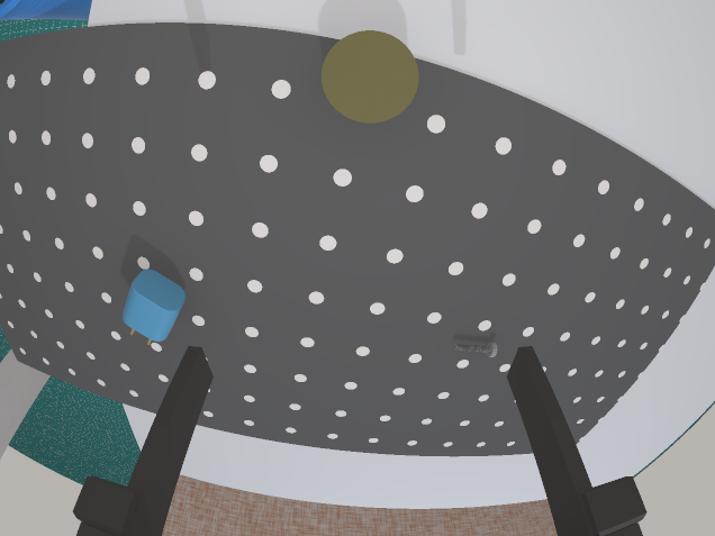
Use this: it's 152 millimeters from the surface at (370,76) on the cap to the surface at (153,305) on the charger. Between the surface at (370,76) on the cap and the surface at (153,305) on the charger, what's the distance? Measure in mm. 152 millimeters
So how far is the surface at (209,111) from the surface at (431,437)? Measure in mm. around 285 millimeters
